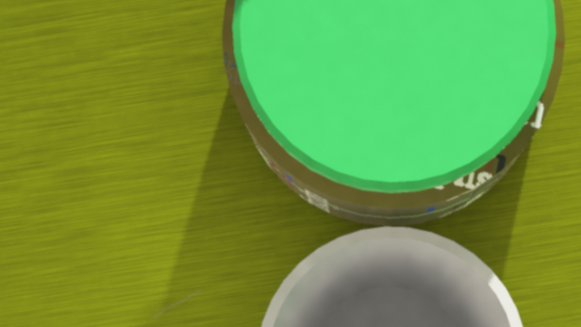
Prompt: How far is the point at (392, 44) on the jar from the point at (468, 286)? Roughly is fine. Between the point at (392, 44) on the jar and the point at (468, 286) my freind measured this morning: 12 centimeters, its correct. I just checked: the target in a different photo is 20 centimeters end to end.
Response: 12 centimeters.

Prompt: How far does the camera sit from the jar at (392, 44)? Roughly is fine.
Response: 99 centimeters.

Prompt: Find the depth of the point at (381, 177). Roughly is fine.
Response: 98 centimeters.

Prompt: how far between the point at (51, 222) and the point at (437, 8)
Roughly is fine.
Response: 23 centimeters.

